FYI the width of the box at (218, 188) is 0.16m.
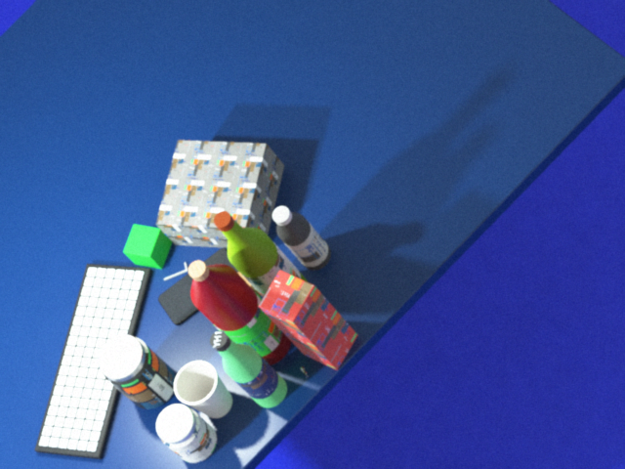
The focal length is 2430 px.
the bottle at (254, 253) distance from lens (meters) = 3.28
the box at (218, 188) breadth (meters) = 0.16
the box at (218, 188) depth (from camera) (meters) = 3.47
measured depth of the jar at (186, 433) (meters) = 3.31
